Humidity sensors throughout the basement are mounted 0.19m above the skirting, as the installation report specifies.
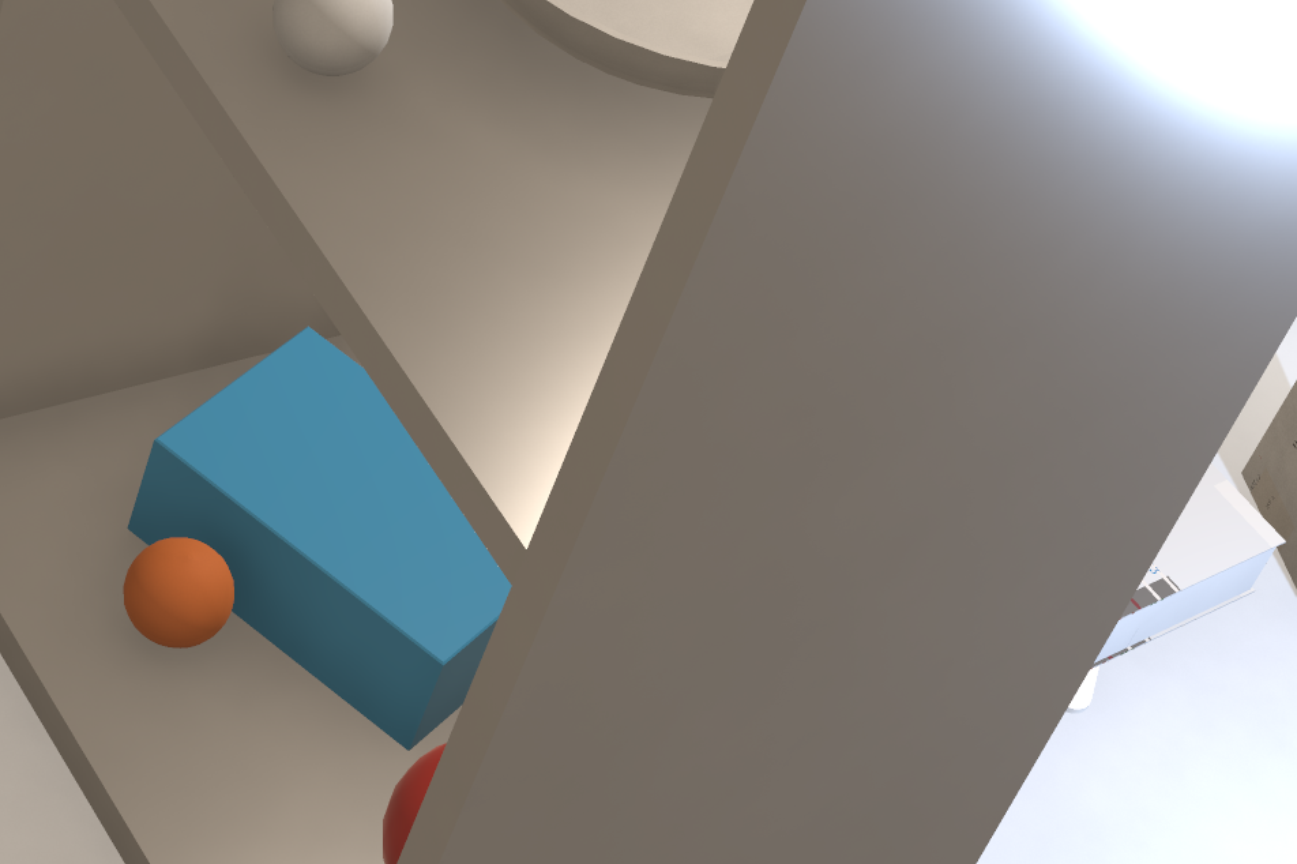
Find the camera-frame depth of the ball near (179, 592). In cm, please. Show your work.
True size: about 4.2 cm
Edge pixels: (124, 592), (233, 592)
Apparent size = 233 - 124 = 109 px
Focal length: about 4150 px
Depth = focal length * true size / apparent size = 4150 * 4.2 / 109 = 159.9 cm
